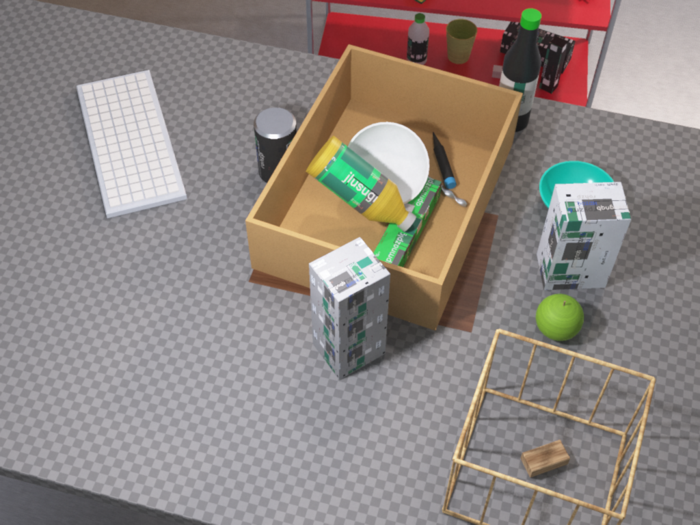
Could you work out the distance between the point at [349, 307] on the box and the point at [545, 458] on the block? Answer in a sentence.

Between the point at [349, 307] on the box and the point at [545, 458] on the block, the distance is 0.34 metres.

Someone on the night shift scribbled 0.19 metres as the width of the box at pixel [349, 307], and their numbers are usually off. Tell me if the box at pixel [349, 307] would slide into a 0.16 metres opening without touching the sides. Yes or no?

yes

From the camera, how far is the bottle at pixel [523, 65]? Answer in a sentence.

Along the camera's viewing axis, the bottle at pixel [523, 65] is 1.6 metres out.

